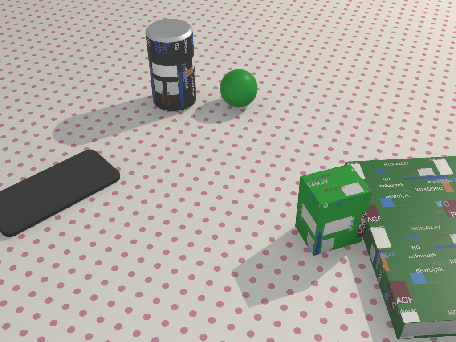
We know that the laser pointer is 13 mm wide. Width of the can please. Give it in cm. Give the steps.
Depth ≈ 79.6 cm
Opposite edges: (149, 66), (194, 64)
Size in the image = √((194 - 149)² + (66 - 64)²) = 45 px
Focal length ≈ 560 px
Actual size = depth × size in the image / focal length = 79.6 × 45 / 560 = 6.4 cm
